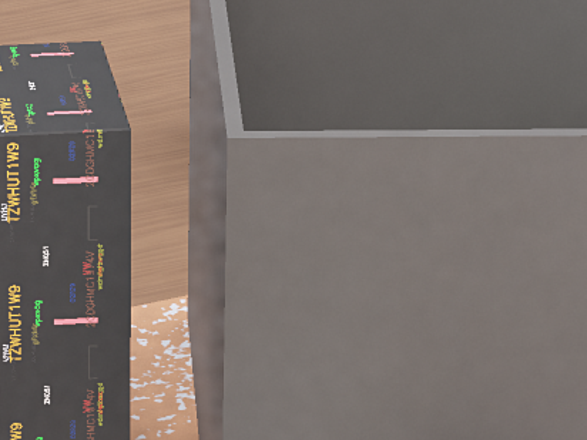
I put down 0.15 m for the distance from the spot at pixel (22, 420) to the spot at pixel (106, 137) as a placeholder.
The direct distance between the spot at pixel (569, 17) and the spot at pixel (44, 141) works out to 0.3 m.
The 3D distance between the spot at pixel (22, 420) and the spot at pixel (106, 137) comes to 0.13 m.
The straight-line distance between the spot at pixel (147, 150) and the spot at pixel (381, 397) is 2.32 m.
